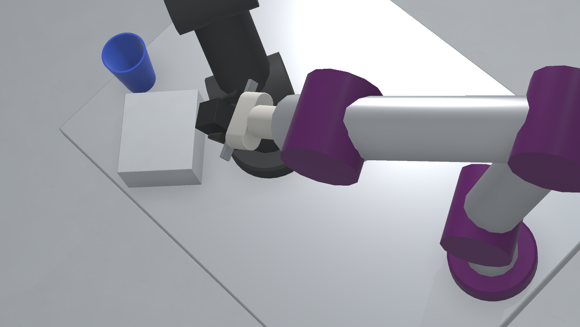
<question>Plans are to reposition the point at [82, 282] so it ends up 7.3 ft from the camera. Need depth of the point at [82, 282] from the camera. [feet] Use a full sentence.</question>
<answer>Relative to the camera, the point at [82, 282] sits at a depth of 9 ft.</answer>
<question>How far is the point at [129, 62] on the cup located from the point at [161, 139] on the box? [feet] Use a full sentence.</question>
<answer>From the point at [129, 62] on the cup to the point at [161, 139] on the box it is 0.6 ft.</answer>
